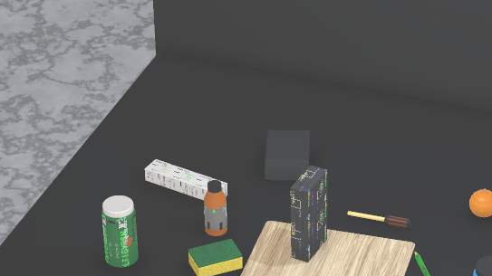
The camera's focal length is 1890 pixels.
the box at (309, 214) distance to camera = 3.86 m
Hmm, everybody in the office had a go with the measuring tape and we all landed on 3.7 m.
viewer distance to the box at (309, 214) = 3.7 m
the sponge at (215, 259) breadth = 0.07 m
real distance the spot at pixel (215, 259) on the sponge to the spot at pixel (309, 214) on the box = 0.21 m
